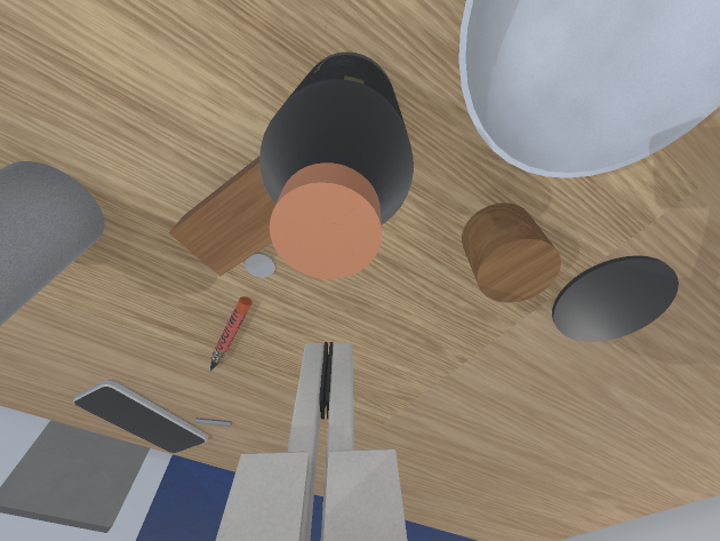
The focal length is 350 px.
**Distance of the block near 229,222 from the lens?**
22.6 centimetres

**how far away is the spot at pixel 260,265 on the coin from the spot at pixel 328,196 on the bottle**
20.4 centimetres

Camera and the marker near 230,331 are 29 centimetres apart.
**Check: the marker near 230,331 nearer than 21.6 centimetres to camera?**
No

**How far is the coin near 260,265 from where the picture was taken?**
25.9 centimetres

